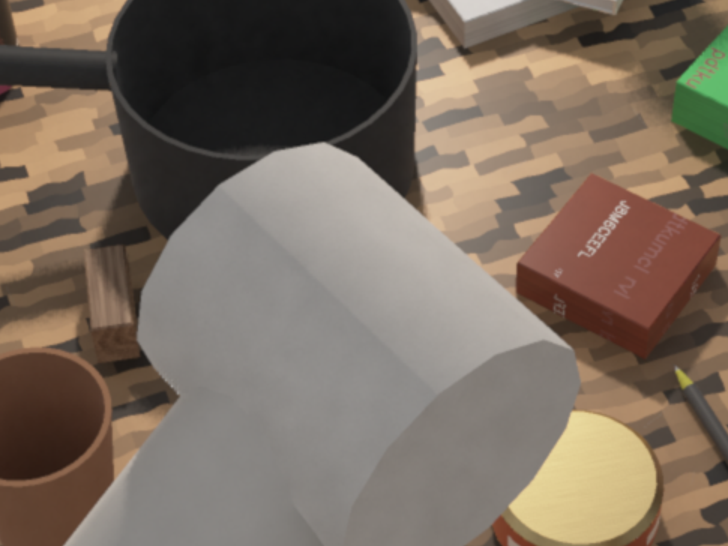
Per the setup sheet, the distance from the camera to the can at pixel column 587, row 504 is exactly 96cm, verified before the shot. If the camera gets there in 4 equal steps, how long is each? 24cm
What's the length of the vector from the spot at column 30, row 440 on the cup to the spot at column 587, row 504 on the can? 27.5cm
